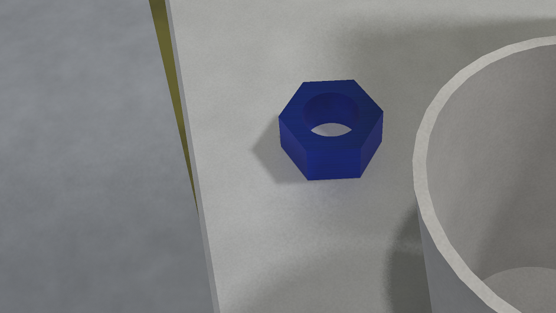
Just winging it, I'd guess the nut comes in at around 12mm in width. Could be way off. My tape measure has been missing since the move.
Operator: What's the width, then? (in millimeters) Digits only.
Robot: 36
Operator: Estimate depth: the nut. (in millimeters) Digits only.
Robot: 306
